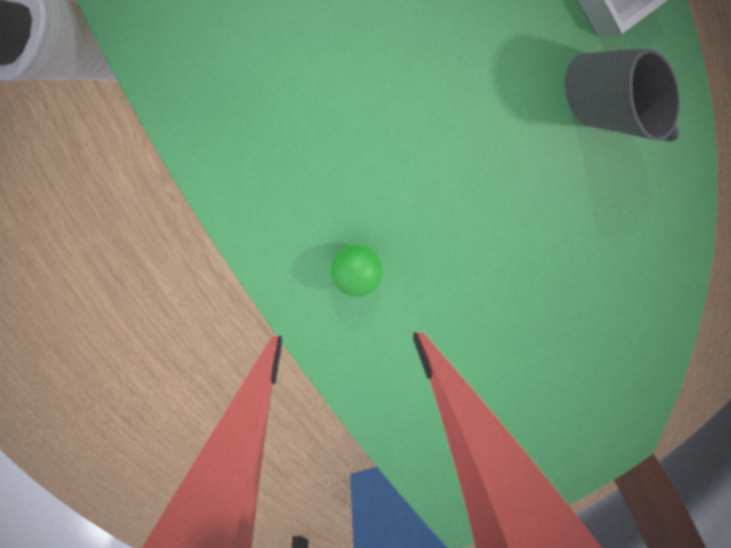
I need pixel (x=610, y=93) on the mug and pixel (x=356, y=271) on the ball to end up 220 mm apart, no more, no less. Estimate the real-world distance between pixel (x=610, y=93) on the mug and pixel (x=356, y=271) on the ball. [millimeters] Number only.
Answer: 234
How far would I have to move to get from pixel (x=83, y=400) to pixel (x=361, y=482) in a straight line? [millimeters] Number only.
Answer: 1674
